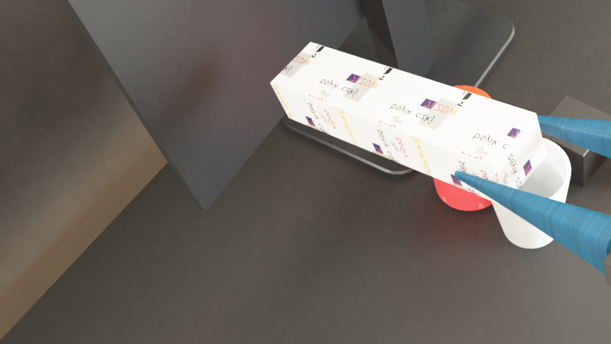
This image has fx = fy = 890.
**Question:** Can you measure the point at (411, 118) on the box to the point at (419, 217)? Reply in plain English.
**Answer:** It comes to 29.6 cm.

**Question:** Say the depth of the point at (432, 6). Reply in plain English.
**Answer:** 95.4 cm, roughly.

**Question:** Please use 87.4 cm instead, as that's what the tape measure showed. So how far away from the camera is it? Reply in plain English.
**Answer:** The answer is 87.4 cm.

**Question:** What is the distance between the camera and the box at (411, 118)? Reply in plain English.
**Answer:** 49.4 cm from the camera.

